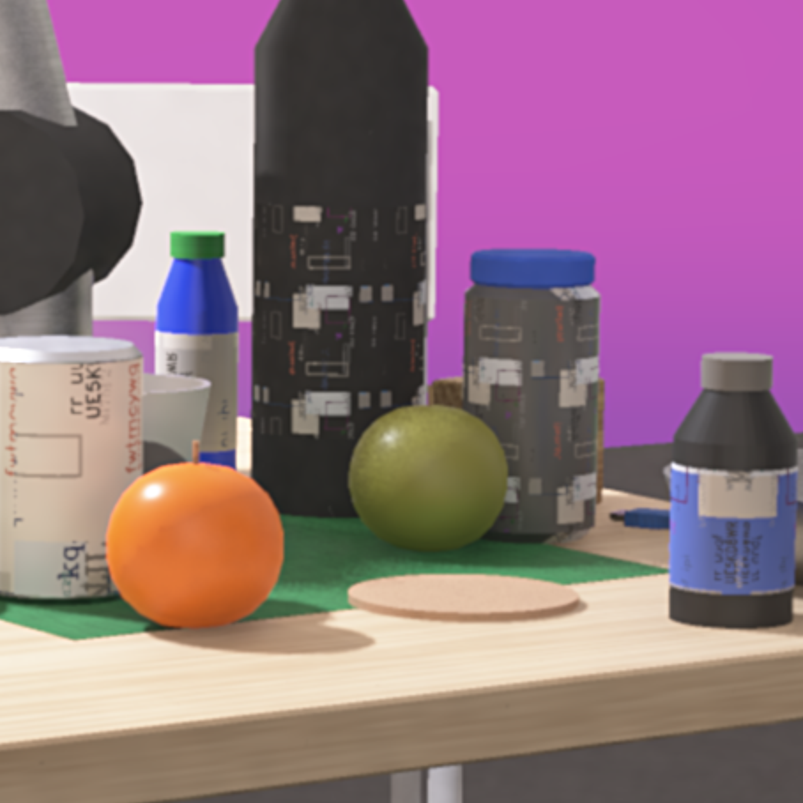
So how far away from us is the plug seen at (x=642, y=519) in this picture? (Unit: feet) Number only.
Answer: 6.2
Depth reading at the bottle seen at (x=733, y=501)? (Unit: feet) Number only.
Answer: 5.3
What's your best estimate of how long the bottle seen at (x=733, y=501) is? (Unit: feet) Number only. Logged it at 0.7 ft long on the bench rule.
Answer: 0.7
